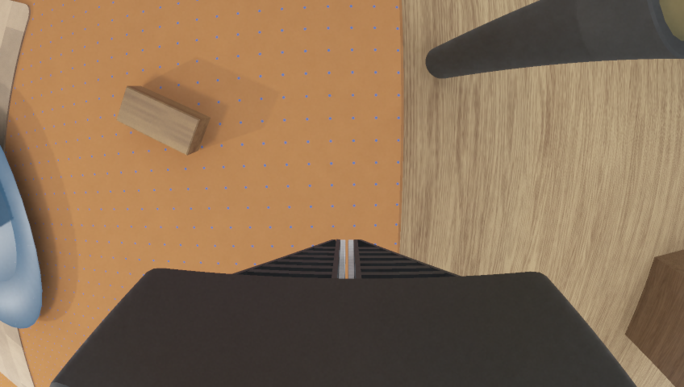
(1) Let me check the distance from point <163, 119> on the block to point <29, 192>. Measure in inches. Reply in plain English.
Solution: The straight-line distance between point <163, 119> on the block and point <29, 192> is 7.1 inches.
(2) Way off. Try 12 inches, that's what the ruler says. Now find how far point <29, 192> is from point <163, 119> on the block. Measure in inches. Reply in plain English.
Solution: Point <163, 119> on the block and point <29, 192> are 12 inches apart.
